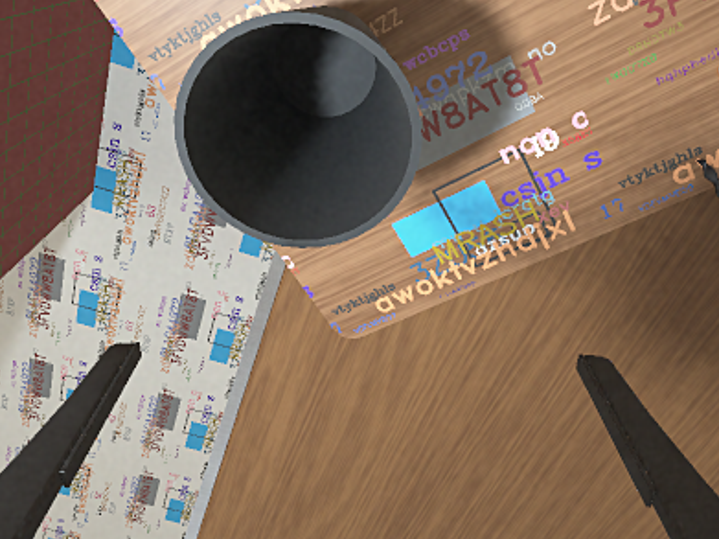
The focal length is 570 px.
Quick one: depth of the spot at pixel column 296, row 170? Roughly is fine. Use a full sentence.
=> Seen from the camera, the spot at pixel column 296, row 170 lies at a depth of 9 in.
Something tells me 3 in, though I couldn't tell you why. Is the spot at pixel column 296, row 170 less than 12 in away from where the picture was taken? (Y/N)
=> Y
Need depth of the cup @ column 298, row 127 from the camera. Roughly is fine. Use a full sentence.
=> The camera sees the cup @ column 298, row 127 at a depth of 10 in.
